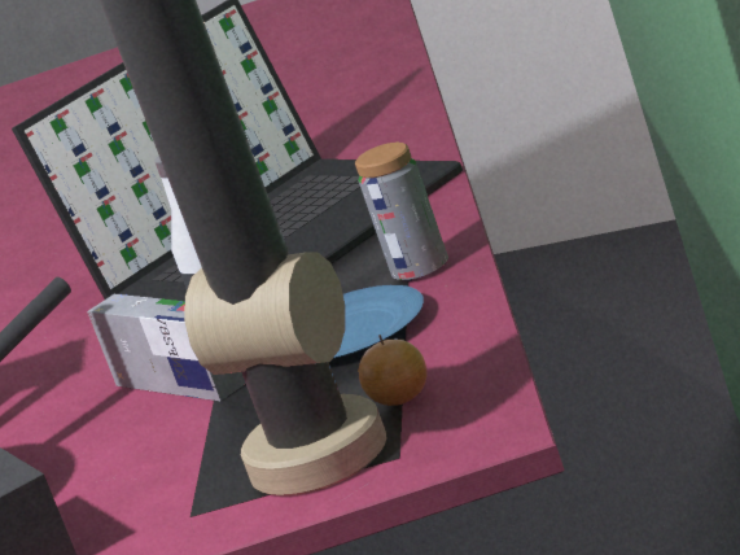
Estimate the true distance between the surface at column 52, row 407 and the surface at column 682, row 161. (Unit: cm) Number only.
122
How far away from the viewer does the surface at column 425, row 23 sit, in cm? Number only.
518
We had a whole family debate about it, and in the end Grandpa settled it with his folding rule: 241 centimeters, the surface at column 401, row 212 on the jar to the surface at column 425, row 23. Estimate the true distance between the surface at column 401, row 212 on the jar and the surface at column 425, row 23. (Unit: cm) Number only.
241
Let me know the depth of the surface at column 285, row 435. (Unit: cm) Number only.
246
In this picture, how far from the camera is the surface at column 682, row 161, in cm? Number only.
375
